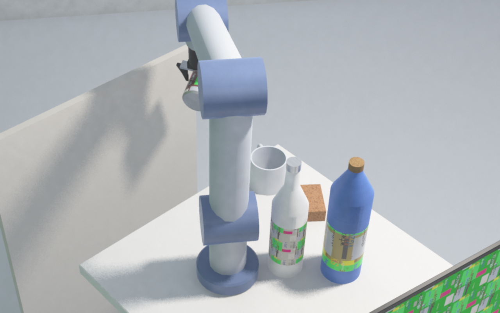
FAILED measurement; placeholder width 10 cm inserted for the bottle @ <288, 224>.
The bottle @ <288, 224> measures 7 cm across.
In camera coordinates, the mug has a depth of 194 cm.
